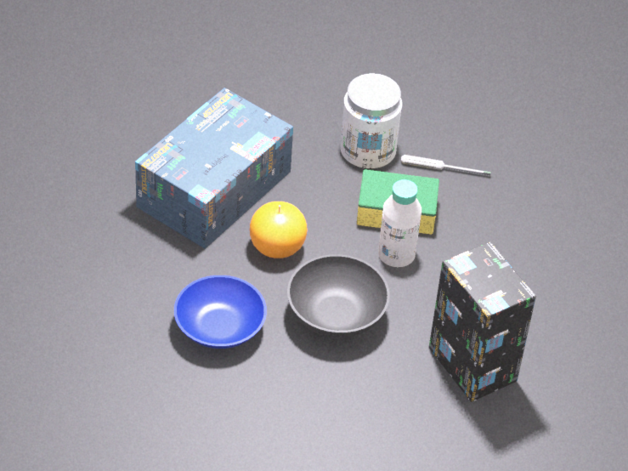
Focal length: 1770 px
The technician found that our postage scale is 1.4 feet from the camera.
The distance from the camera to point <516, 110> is 8 feet.
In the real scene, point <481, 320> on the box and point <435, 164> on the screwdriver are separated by 1.3 feet, point to point.
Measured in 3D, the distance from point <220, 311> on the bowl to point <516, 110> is 1.8 feet.
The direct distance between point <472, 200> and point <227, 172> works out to 1.1 feet.
